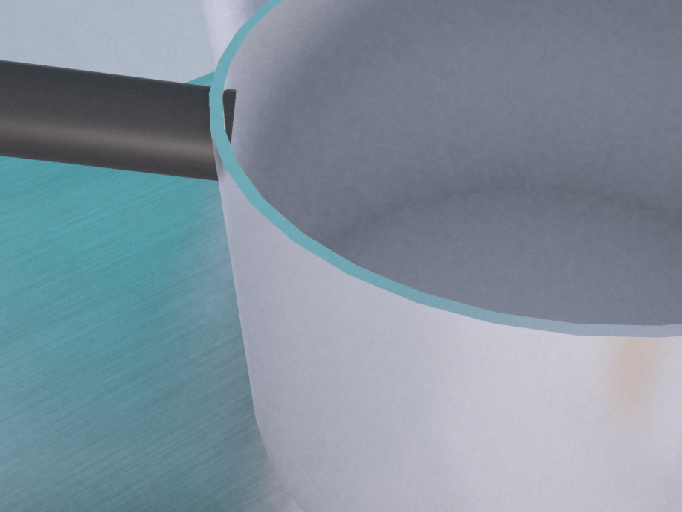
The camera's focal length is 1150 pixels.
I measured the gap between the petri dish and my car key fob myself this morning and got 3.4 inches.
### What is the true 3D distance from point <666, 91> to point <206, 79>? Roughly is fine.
About 7 inches

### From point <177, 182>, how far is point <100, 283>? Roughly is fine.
About 2 inches

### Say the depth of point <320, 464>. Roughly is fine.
About 10 inches

